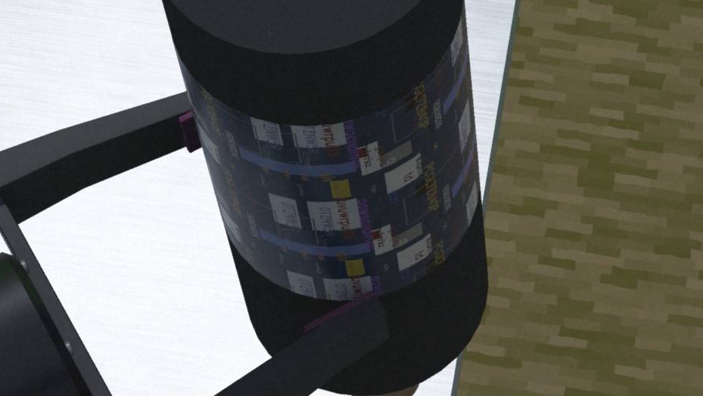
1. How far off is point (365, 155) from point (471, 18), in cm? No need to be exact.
roughly 53 cm
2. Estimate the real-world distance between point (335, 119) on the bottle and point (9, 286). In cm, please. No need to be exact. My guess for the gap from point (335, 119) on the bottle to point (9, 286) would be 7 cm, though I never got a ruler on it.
roughly 14 cm
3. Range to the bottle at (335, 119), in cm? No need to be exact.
roughly 75 cm
